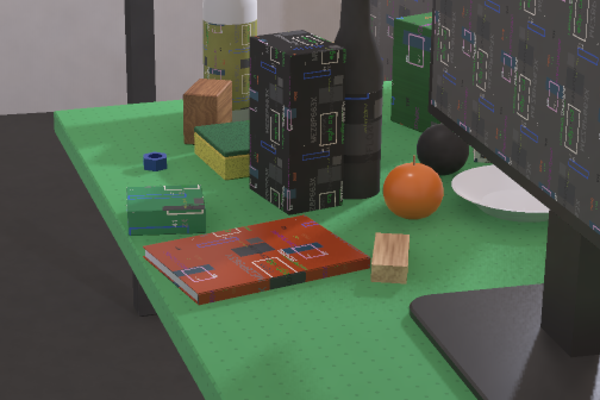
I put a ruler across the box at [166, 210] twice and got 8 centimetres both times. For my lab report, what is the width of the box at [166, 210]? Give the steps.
True span ~ 8.0 cm (as stated)
Answer: 8.0 cm
